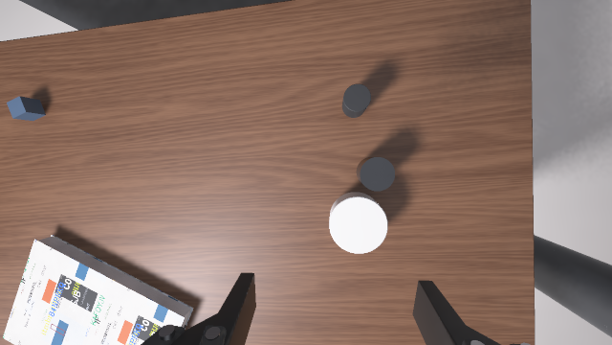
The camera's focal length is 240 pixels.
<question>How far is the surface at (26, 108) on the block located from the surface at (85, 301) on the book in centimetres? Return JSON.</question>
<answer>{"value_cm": 23.2}</answer>
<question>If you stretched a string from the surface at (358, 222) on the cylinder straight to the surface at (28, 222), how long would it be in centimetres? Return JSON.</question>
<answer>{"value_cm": 40.9}</answer>
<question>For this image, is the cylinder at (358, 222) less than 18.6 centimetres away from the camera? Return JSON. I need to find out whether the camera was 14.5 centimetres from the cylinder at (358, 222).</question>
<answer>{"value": false}</answer>
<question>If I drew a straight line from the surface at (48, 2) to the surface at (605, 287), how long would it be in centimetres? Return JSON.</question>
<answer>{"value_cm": 125.3}</answer>
